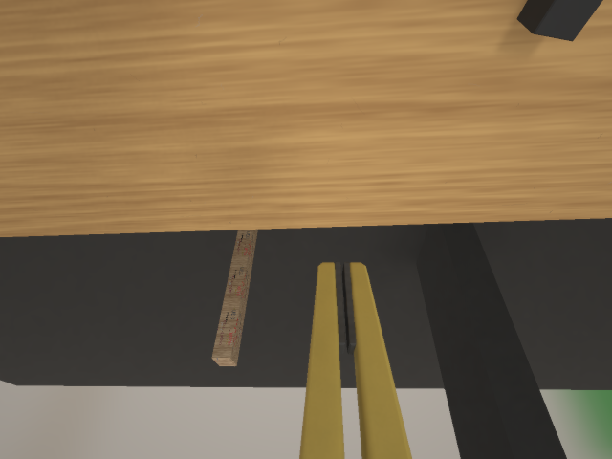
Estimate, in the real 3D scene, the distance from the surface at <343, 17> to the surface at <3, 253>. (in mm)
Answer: Around 2439 millimeters.
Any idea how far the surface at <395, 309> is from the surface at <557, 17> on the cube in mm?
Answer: Around 2285 millimeters.
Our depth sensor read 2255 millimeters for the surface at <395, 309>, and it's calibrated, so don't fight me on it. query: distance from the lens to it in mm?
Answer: 2255 millimeters.
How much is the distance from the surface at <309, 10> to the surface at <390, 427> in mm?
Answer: Around 162 millimeters.
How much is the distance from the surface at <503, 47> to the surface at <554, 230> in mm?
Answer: Around 1784 millimeters.
